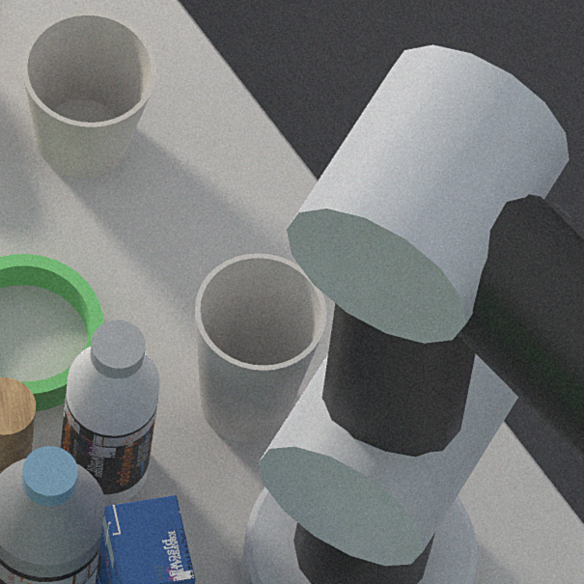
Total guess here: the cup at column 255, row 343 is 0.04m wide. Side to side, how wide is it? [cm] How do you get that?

Distance ≈ 290.0 cm
Opposite edges: (197, 347), (316, 347)
Span in the image = 316 − 197 = 119 px
Focal length ≈ 5160 px
Real span = distance × span in the image ÷ focal length = 290.0 × 119 ÷ 5160 = 6.7 cm
